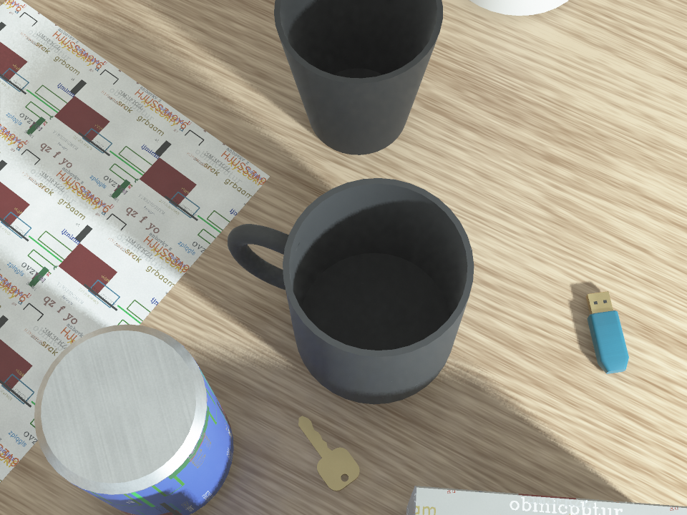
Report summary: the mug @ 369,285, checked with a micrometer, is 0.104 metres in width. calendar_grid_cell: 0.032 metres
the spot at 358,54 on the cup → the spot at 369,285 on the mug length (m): 0.154
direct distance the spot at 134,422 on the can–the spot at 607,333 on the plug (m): 0.281
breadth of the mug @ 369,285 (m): 0.104
